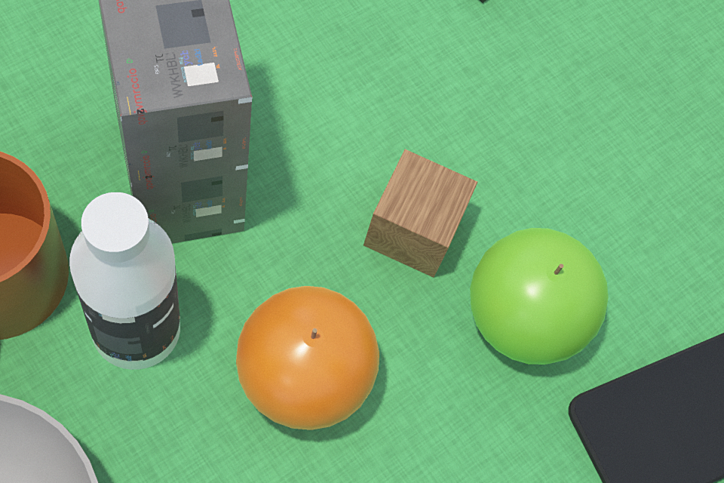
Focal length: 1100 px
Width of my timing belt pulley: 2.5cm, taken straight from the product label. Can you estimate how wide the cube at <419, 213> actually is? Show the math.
Distance ≈ 63.7 cm
Endpoints: (382, 196), (456, 229)
Apparent size = √((456 - 382)² + (229 - 196)²) = 81 px
True size = distance · apparent size / focal length = 63.7 · 81 / 1100 = 4.7 cm
